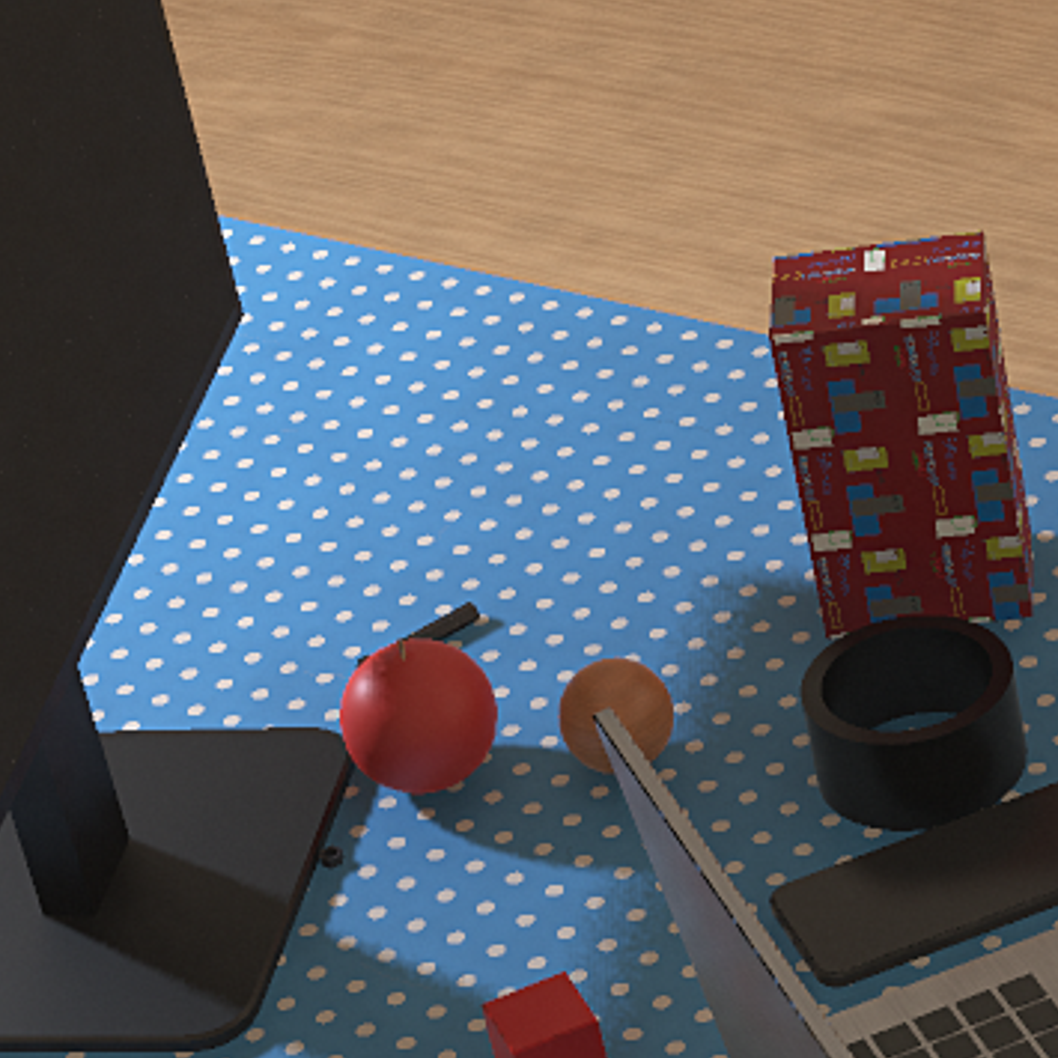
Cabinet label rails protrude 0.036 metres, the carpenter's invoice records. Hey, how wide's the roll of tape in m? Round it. 0.1
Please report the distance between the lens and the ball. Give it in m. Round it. 2.2
